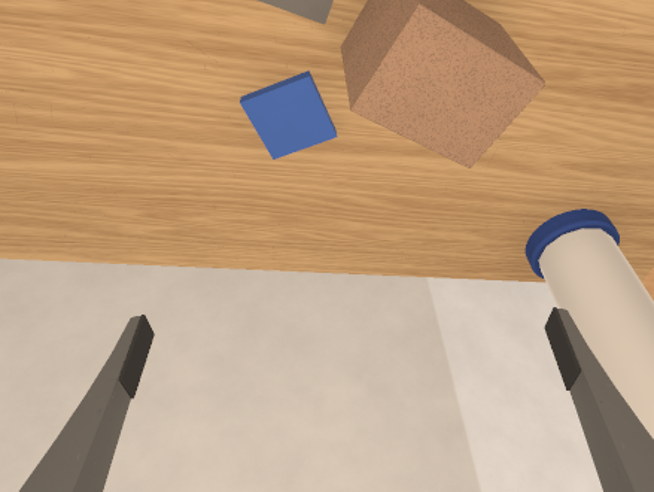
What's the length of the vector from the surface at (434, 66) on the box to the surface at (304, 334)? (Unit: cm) about 38.7 cm
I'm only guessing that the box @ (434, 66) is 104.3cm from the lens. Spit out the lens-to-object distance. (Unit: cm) about 26.7 cm
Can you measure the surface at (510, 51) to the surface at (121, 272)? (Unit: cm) about 51.1 cm
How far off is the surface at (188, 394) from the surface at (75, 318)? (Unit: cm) about 16.2 cm
